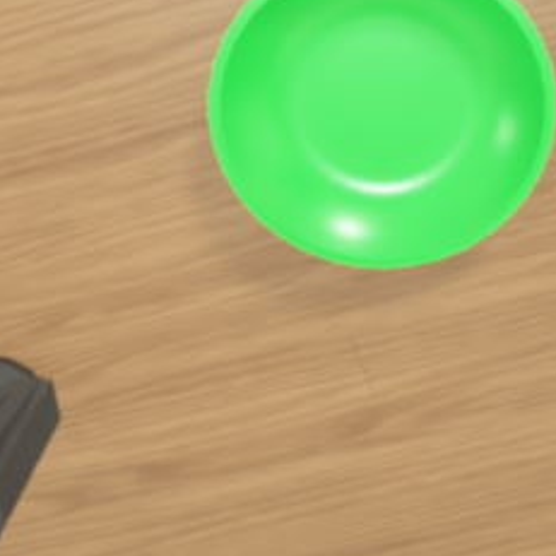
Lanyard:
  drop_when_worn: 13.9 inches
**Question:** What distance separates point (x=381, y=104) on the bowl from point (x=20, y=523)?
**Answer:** Roughly 8.4 inches.

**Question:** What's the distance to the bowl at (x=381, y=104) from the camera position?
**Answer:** 8.8 inches, roughly.

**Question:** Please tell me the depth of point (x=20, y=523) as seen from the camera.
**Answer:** Roughly 13.2 inches.

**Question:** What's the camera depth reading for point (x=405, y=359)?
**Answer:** Point (x=405, y=359) sits about 10.9 inches away.

